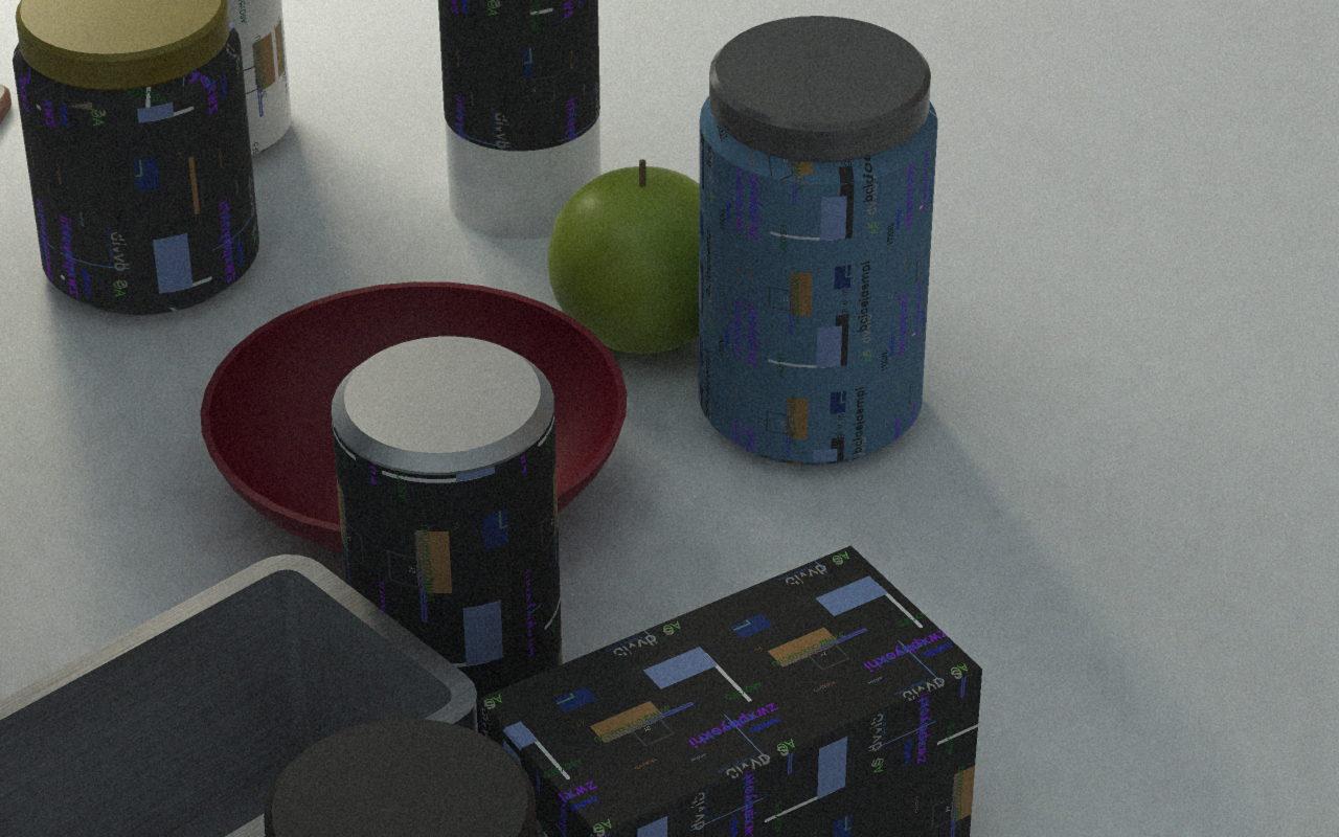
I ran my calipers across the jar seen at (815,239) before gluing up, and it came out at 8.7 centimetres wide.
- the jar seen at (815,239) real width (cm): 8.7
